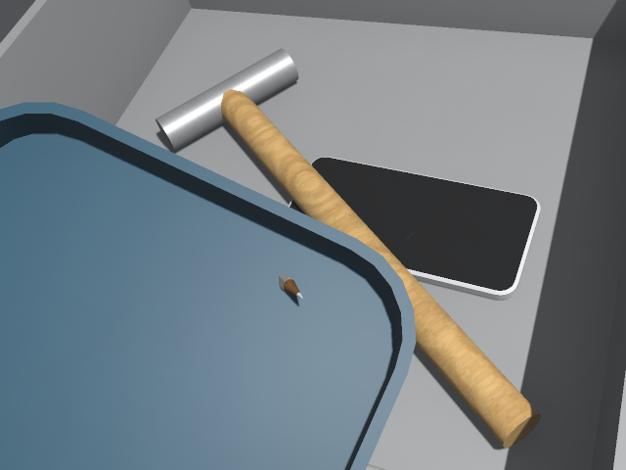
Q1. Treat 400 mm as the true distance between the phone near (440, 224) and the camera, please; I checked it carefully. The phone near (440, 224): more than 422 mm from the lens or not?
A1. No.

